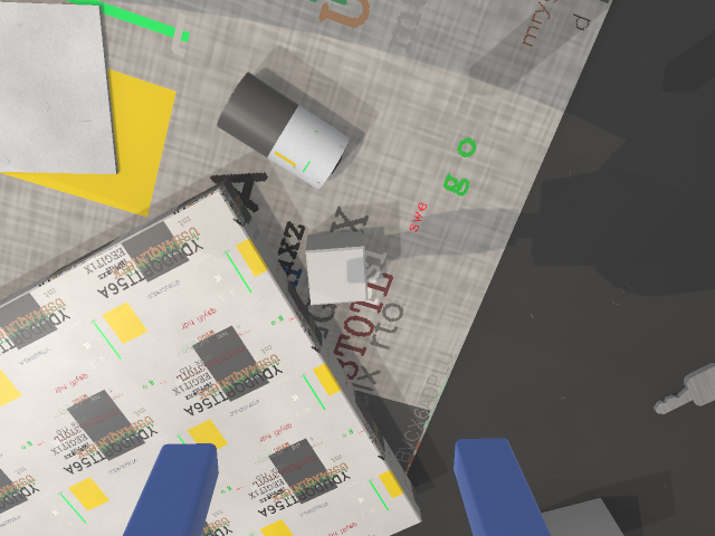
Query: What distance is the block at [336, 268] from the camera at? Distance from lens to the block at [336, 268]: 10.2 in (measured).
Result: 10.2 in.
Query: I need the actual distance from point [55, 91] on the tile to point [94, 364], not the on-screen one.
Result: 4.8 in.
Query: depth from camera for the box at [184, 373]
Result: 10.8 in.
